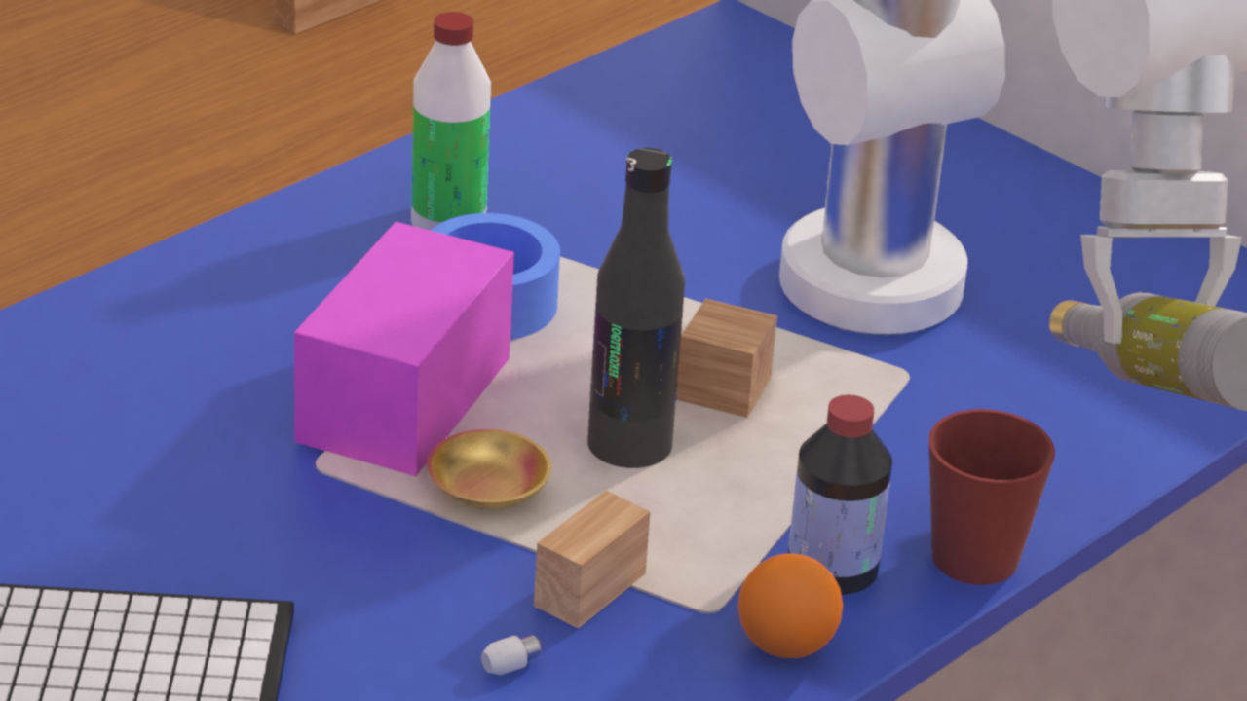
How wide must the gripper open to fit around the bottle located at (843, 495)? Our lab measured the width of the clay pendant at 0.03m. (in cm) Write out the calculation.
Depth: about 195.5 cm
Edges: (795, 488), (888, 499)
Size in the image = sqrt((888 - 795)^2 + (499 - 488)^2) = 94 px
Focal length: about 3000 px
Actual size = depth * size in the image / focal length = 195.5 * 94 / 3000 = 6.1 cm
